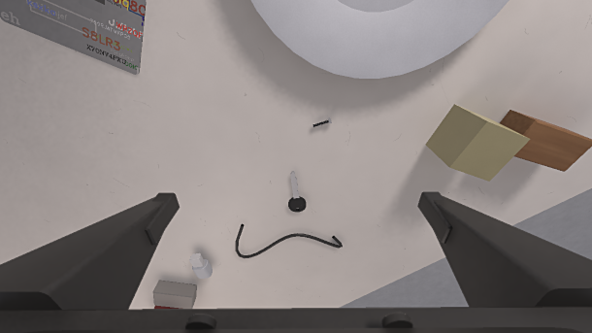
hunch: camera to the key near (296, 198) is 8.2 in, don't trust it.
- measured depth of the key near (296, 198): 9.5 in
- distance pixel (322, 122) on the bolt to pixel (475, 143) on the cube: 4.4 in
